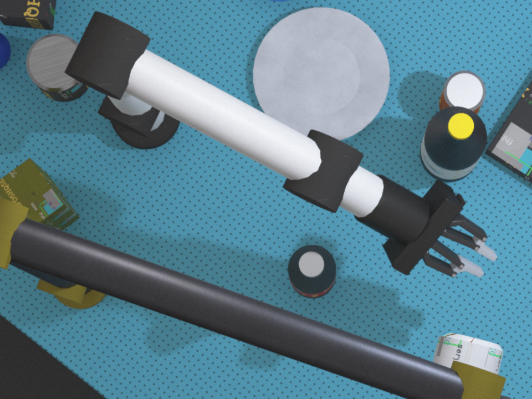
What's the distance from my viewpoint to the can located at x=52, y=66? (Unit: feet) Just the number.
10.3
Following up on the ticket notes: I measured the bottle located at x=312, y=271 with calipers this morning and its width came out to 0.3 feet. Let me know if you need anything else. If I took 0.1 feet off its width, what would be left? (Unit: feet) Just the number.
0.2
